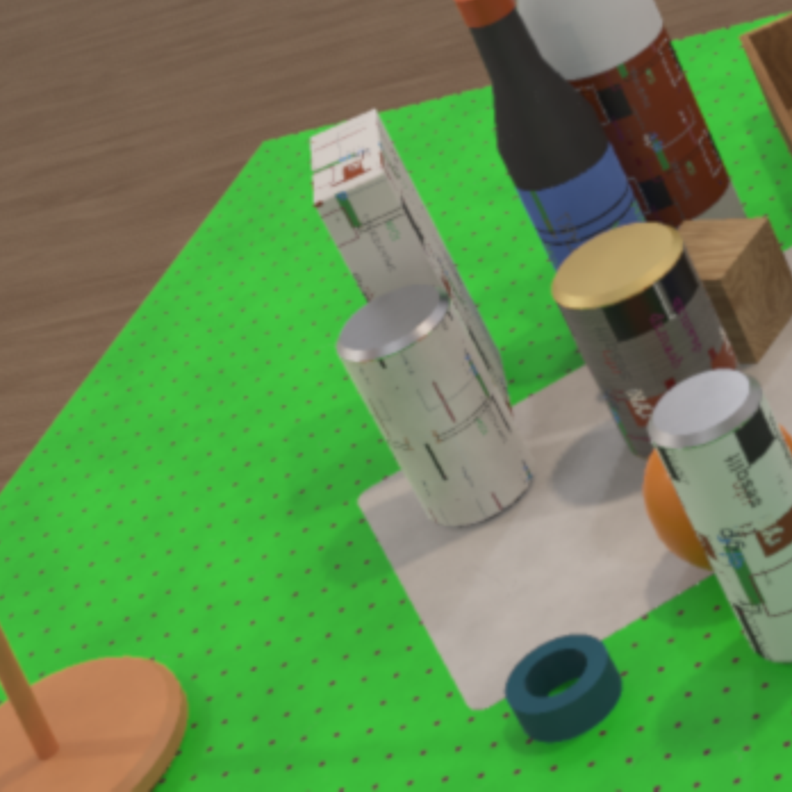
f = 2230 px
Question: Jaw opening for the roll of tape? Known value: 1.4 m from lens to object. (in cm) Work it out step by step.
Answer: Depth = 140.0 cm (from the question)
Opposite edges: (514, 714), (610, 662)
Size in pixels = √((610 - 514)² + (714 - 662)²) = 109 px
True size = depth × size in pixels / focal length = 140.0 × 109 / 2230 = 6.8 cm
